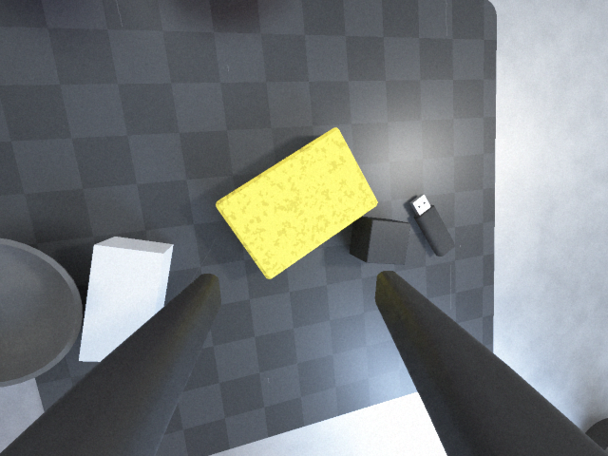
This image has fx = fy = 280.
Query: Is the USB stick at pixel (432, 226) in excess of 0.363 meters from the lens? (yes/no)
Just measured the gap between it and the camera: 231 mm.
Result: No.
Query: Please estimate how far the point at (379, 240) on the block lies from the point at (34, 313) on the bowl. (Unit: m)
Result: Approximately 0.225 meters.
